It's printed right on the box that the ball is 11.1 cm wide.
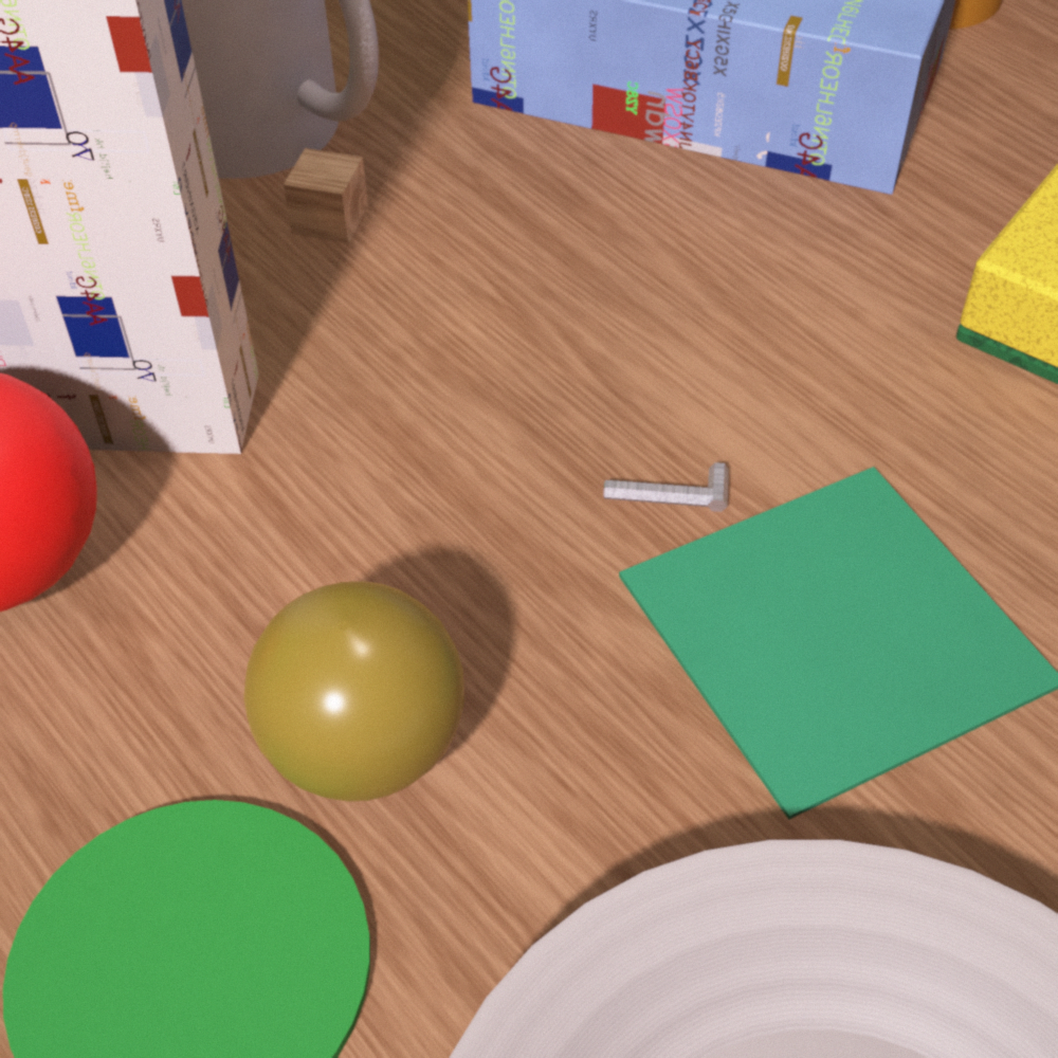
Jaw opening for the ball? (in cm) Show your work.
Real size ≈ 11.1 cm, as given
No estimate is needed, so the answer is 11.1 cm.
